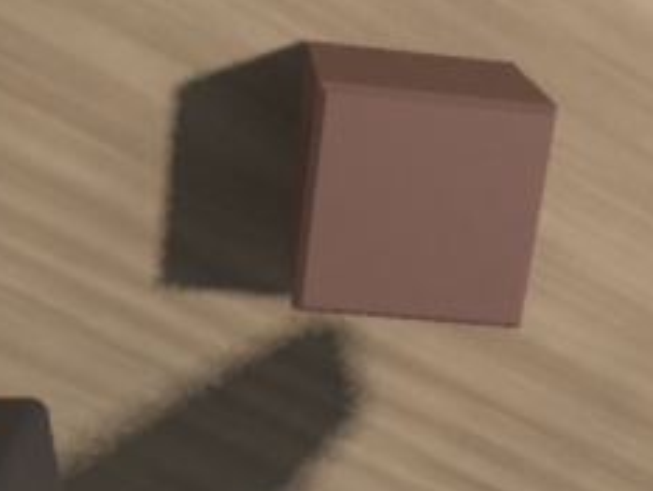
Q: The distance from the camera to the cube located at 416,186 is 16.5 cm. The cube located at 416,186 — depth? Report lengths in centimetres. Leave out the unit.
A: 16.5
